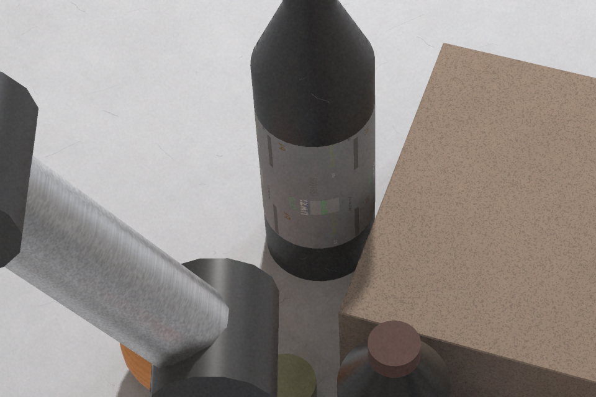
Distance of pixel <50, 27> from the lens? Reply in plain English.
About 50.7 inches from the camera.
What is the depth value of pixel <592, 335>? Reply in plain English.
Looks like 39.8 inches.
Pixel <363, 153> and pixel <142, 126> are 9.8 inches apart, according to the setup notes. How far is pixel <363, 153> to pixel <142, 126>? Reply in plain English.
From what you told me, 9.8 inches.
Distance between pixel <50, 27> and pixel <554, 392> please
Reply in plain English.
It comes to 20.9 inches.
